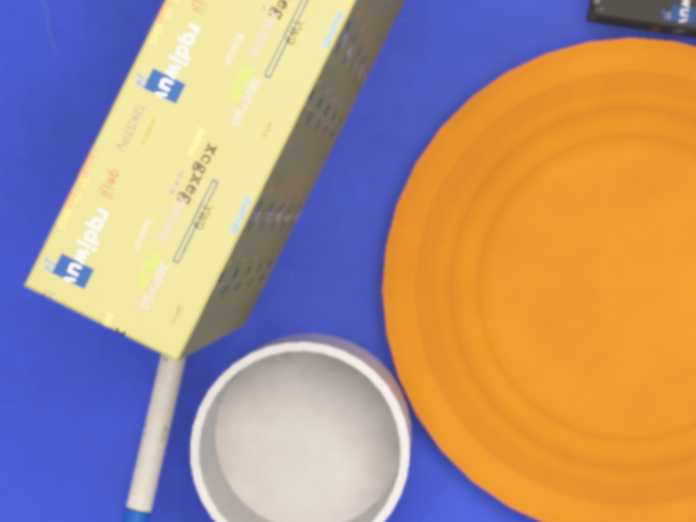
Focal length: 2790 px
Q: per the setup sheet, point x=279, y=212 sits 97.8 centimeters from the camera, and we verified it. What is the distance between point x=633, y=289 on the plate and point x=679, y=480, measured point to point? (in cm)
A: It comes to 7.8 centimeters.
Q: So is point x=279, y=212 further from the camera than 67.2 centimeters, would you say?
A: Yes.
